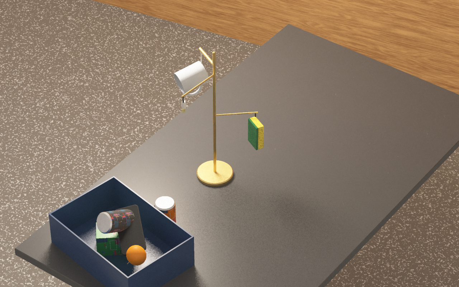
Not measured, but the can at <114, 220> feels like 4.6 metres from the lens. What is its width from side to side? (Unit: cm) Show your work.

Depth ≈ 438.6 cm
Endpoints: (114, 210), (116, 231)
Span in pixels = √((116 − 114)² + (231 − 210)²) = 21 px
Focal length ≈ 1450 px
Real span = depth × span in pixels ÷ focal length = 438.6 × 21 ÷ 1450 = 6.4 cm
